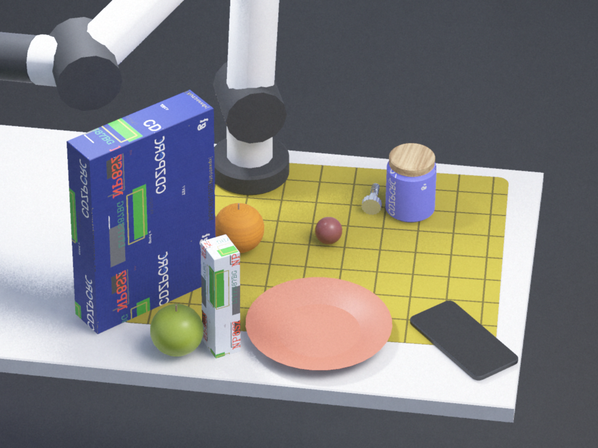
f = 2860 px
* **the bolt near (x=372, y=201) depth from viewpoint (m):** 4.18
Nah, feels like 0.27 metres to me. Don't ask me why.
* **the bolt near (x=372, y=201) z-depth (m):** 4.18
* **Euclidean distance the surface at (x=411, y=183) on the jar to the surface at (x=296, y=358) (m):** 0.36
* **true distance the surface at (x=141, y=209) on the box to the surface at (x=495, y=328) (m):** 0.52
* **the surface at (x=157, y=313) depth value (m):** 3.92
